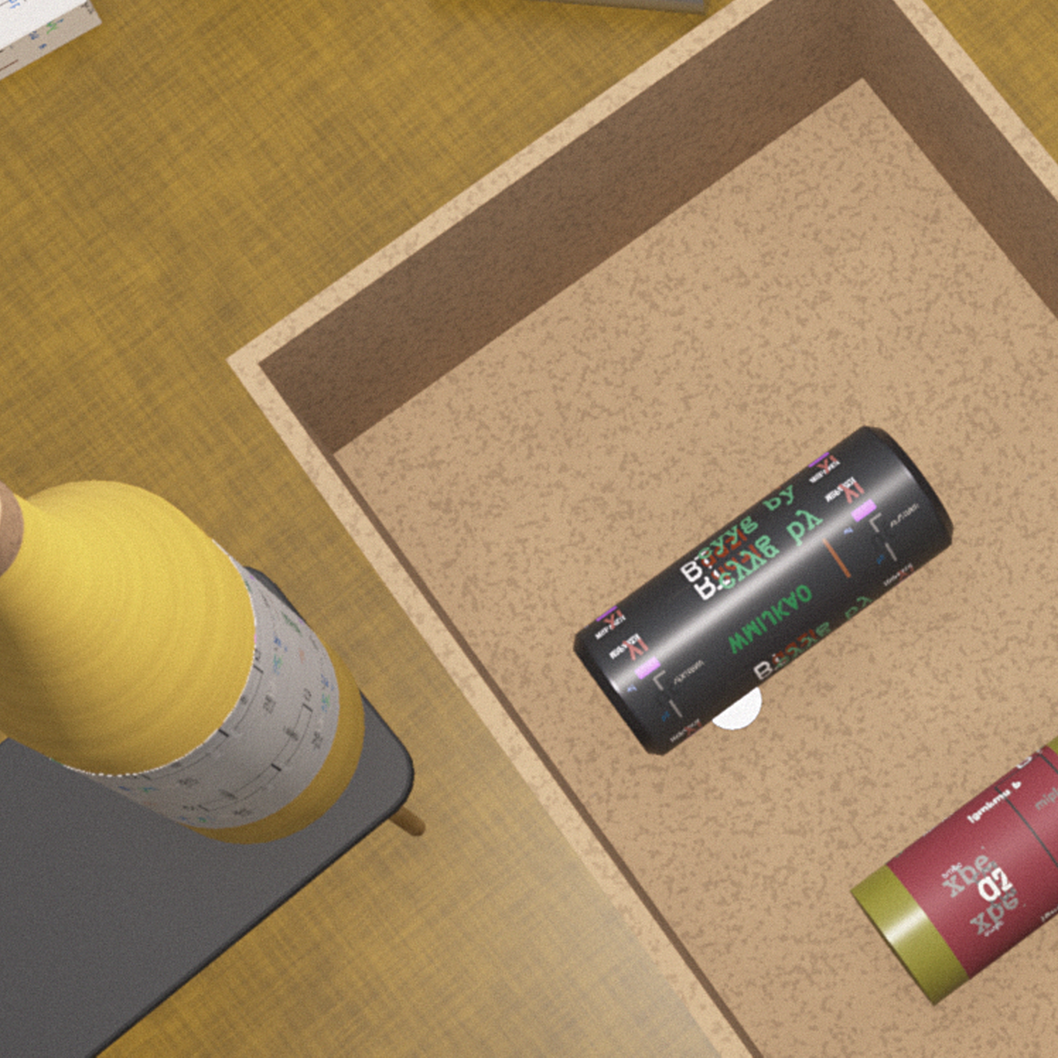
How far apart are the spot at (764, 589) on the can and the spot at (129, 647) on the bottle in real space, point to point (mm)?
296 millimeters
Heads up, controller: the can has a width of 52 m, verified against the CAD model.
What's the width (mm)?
I think there's been a mix-up: it looks like 52 millimeters, not 52 m.
